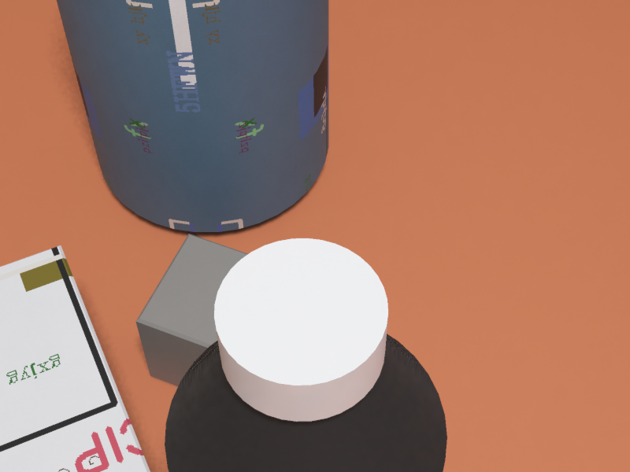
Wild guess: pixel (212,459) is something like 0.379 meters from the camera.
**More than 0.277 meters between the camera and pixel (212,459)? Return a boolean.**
false

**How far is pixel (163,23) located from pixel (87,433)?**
I'd say 0.113 meters.

